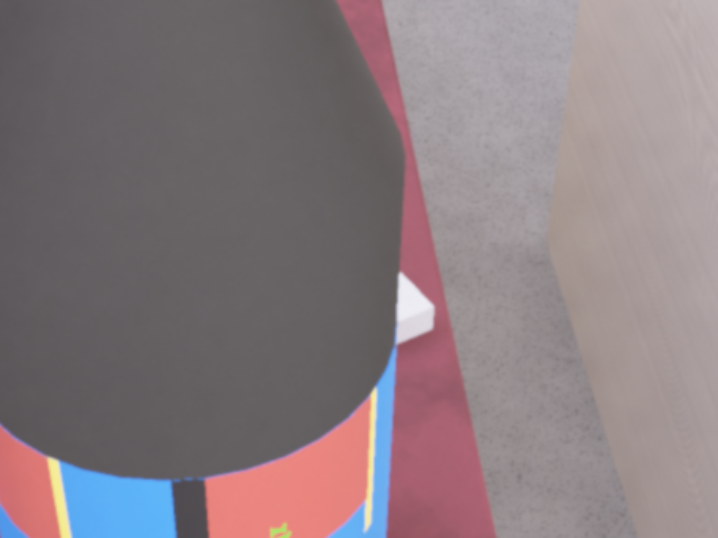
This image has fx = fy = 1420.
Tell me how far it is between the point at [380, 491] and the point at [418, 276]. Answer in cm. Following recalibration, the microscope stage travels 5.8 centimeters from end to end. 23.2 centimeters or so.
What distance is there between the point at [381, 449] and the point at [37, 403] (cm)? About 6.6 centimeters apart.
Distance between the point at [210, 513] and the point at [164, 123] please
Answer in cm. It comes to 7 centimeters.
